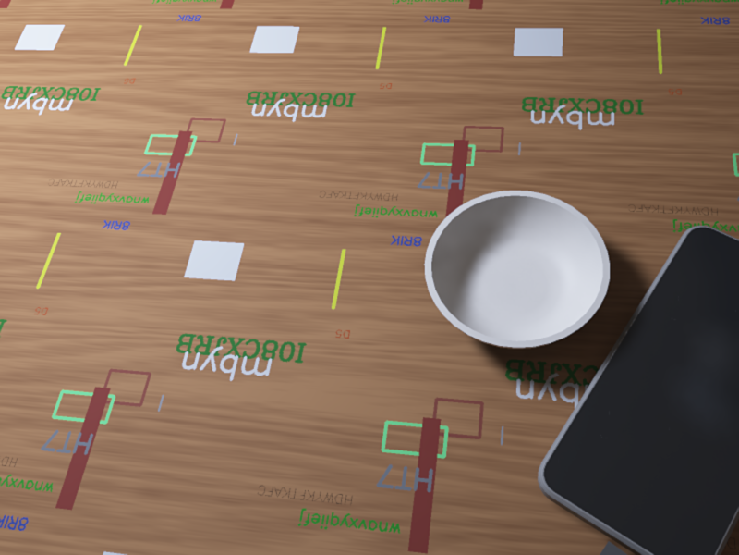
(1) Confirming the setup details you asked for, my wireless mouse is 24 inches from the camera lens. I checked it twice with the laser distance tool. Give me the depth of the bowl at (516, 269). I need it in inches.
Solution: 14.8
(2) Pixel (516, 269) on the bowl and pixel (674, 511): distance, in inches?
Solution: 5
